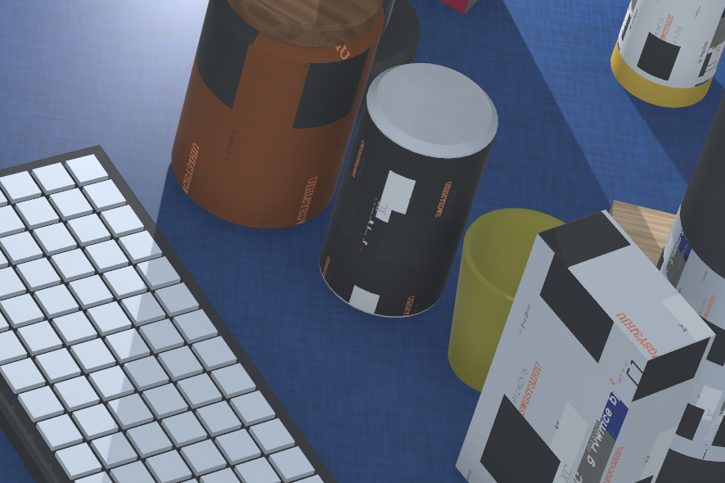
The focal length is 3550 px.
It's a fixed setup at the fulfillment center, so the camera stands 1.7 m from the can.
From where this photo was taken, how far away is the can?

The distance between the lens and the can is 1.7 m.

